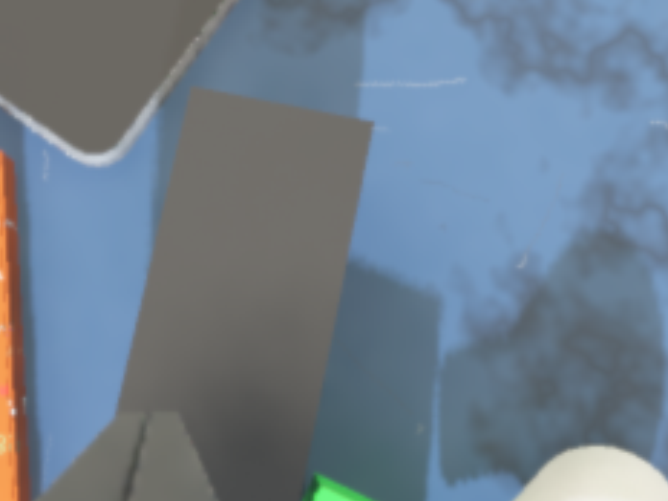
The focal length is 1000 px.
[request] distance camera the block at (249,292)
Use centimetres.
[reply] 22 cm
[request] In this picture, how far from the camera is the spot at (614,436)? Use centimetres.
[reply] 28 cm
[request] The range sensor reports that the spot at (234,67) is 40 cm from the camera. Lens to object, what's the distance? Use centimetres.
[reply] 40 cm
